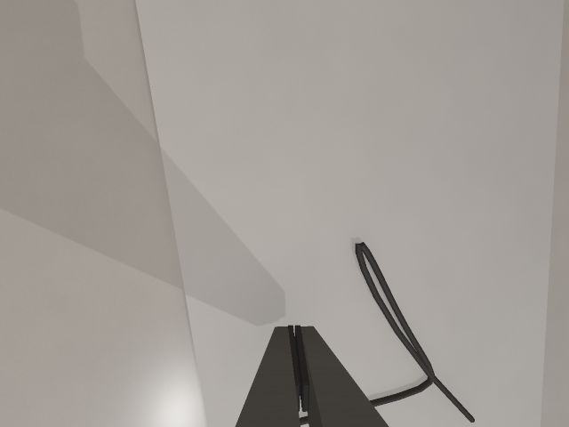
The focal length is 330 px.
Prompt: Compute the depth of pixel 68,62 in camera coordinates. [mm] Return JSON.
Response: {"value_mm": 118}

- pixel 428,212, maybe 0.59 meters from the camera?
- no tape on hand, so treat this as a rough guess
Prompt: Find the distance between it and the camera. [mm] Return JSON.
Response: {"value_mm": 169}

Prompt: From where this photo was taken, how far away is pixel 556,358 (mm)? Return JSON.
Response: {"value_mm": 217}

